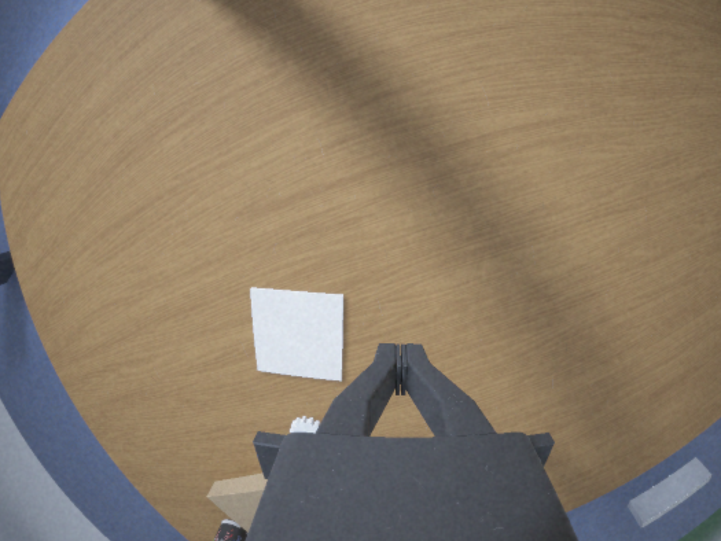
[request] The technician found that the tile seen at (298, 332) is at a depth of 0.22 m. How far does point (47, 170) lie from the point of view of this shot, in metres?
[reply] 0.22 m
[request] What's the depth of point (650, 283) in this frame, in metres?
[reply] 0.19 m
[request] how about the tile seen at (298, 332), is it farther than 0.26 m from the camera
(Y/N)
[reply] N
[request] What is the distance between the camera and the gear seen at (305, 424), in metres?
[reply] 0.23 m
